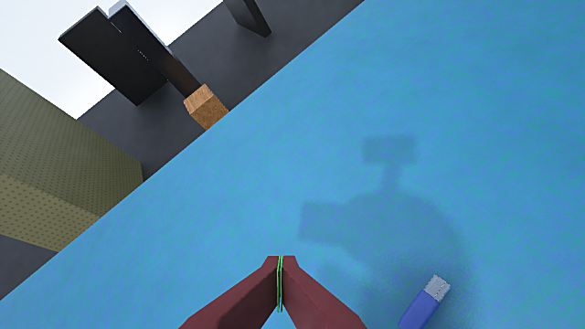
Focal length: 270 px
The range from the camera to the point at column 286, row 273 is 5.2 in.
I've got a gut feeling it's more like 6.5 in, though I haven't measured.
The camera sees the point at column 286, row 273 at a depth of 5.2 in.
